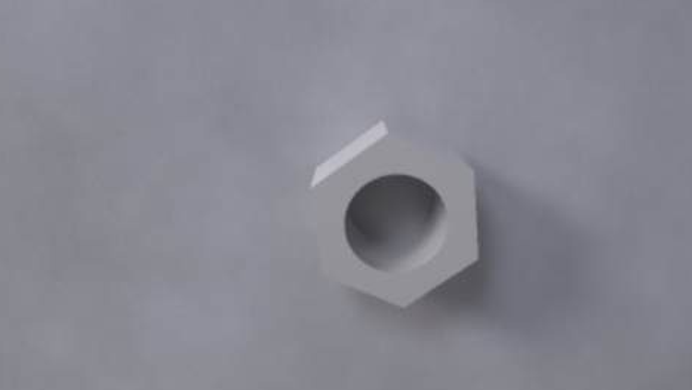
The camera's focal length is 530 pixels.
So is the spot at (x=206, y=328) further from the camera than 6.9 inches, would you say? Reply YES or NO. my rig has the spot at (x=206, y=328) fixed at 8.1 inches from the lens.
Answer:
YES
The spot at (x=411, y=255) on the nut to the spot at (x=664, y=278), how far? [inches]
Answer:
4 inches
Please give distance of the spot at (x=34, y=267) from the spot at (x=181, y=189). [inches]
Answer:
2.5 inches
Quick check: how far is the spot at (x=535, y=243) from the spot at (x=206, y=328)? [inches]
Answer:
5 inches
